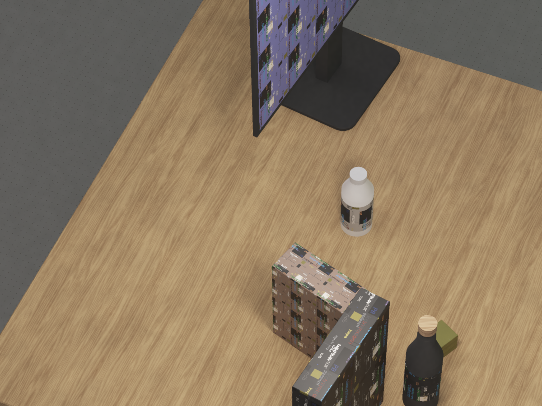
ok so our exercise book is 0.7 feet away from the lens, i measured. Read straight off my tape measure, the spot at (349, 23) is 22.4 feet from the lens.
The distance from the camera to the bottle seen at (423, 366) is 14 feet.
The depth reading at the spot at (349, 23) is 22.4 feet.
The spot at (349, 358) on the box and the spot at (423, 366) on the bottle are 1 foot apart.
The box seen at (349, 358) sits 13.3 feet from the camera.
